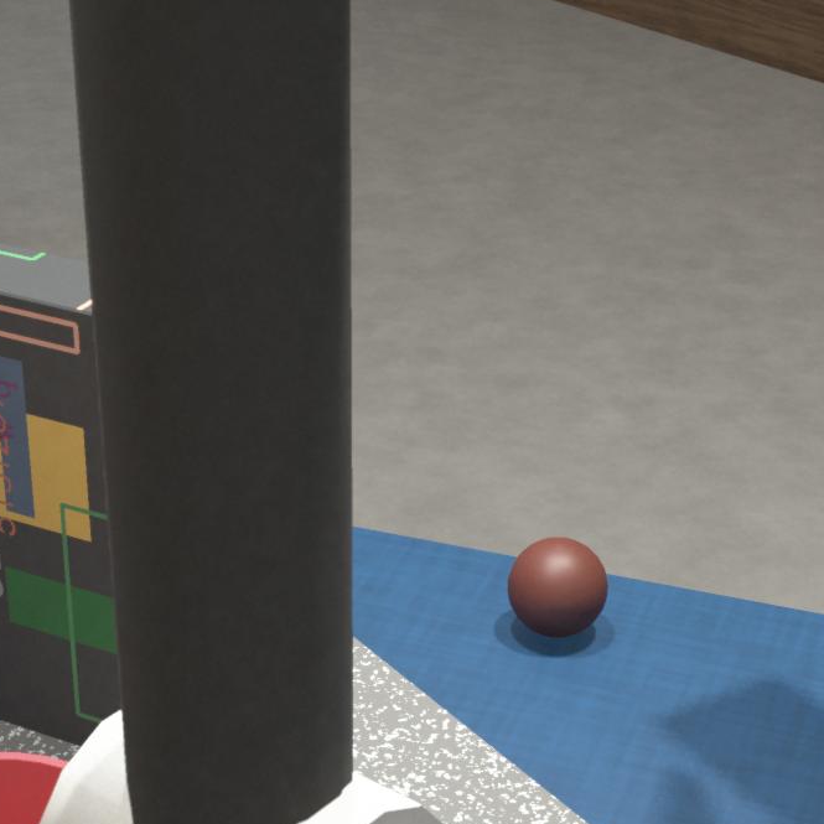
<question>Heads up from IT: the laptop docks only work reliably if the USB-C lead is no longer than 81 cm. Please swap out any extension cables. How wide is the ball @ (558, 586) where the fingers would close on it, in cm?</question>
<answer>Around 3.9 cm, I'd say.</answer>
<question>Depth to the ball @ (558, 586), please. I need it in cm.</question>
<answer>Around 80.3 cm.</answer>
